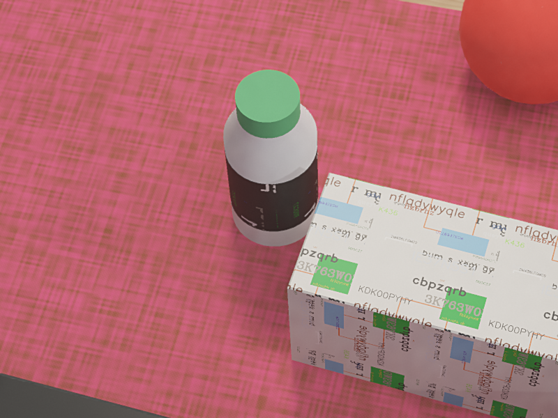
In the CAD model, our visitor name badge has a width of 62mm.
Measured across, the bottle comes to 43mm.
